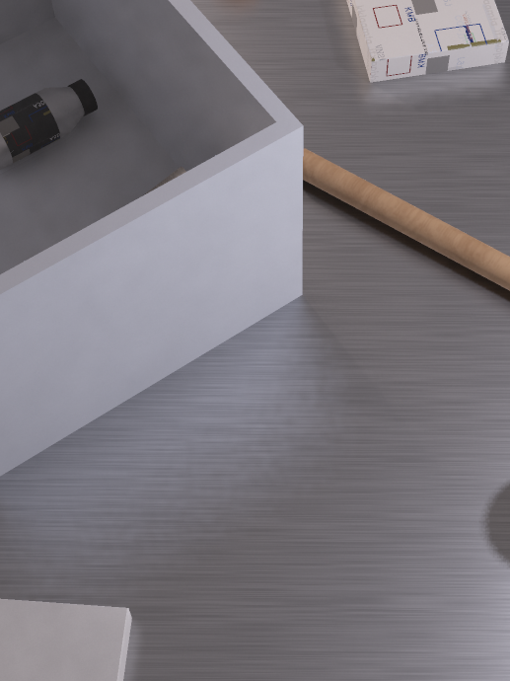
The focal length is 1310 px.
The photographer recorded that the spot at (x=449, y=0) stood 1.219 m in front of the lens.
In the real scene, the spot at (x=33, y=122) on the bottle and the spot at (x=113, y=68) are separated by 0.093 m, point to point.
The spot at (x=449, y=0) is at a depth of 1.219 m.
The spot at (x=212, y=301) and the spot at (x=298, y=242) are 0.082 m apart.
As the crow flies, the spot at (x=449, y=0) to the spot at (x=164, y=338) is 0.452 m.
